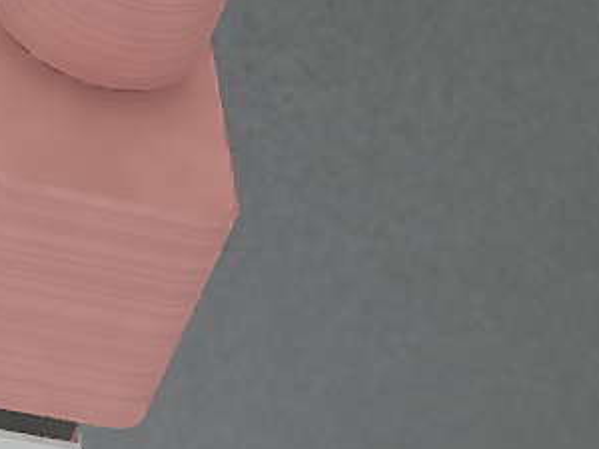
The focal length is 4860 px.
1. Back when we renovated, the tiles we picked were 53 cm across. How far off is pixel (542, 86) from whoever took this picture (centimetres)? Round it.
173 cm
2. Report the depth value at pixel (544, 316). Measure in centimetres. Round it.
163 cm
